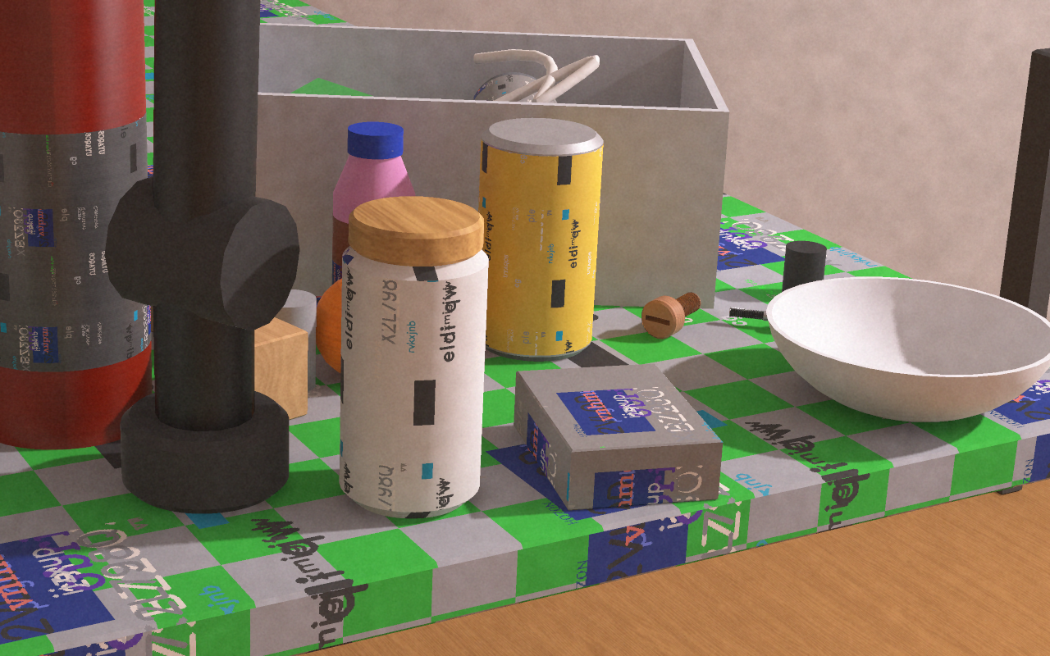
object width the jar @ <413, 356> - 2.5 in
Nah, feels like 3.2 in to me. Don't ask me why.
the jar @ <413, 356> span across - 2.5 in
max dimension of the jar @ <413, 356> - 5.7 in
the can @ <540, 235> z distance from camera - 41.8 in
